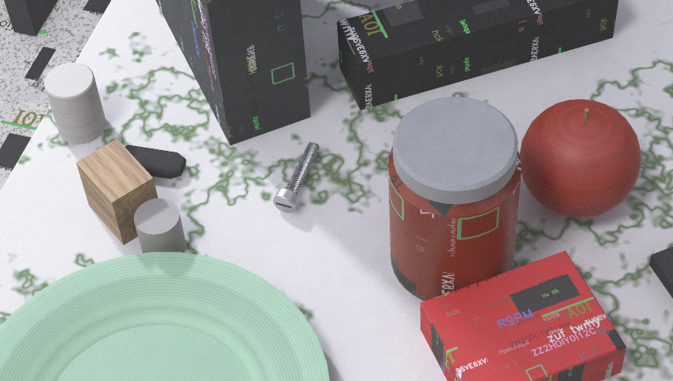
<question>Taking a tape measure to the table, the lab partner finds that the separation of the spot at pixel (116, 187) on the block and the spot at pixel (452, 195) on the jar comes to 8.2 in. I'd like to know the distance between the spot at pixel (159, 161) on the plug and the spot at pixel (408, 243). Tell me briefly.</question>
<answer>Straight line: 7.3 in.</answer>
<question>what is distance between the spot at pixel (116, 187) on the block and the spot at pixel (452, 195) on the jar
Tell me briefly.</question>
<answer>You said it's 8.2 in.</answer>
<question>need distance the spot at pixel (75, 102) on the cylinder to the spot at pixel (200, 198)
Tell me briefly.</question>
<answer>It comes to 3.8 in.</answer>
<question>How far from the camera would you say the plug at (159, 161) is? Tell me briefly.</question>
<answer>It's 33.4 in away.</answer>
